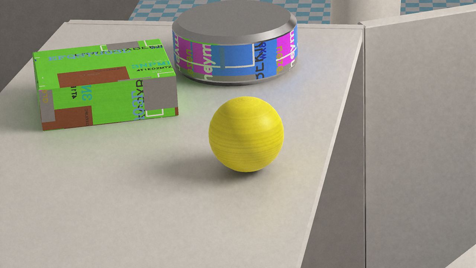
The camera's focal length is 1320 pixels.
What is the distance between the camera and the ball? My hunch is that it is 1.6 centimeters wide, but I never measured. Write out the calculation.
Actual size ≈ 4.2 cm
Opposite edges: (208, 134), (283, 134)
Apparent size = 283 − 208 = 75 px
Distance from the camera = focal length × actual size / apparent size = 1320 × 4.2 / 75 = 73.9 cm
